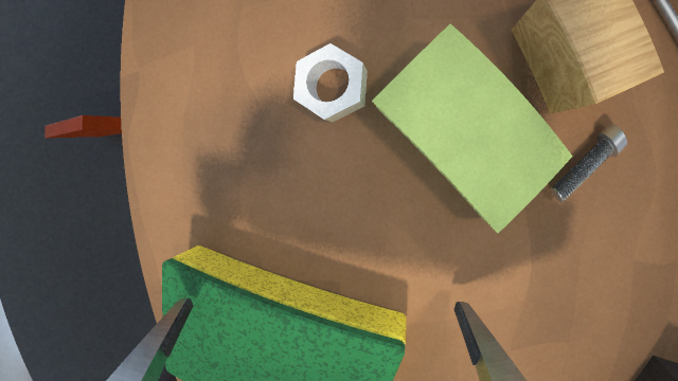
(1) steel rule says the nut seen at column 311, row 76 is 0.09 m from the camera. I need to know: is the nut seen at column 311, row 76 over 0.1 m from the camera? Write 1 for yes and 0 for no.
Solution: 0
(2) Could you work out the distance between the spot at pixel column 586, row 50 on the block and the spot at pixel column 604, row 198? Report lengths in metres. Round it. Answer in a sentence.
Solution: I get 0.05 m.
